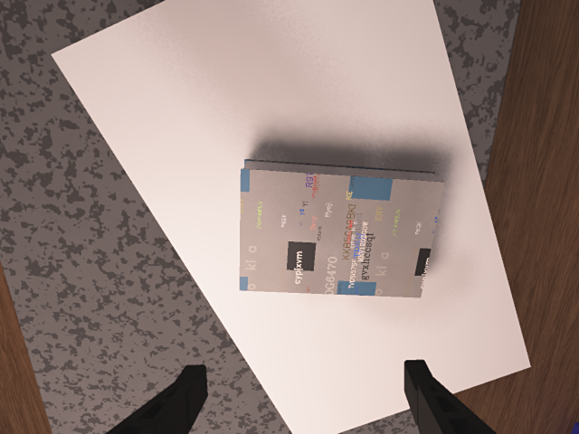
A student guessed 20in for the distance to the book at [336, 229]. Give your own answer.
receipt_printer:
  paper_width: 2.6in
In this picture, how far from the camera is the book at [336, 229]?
Relative to the camera, the book at [336, 229] sits at a depth of 16.9in.
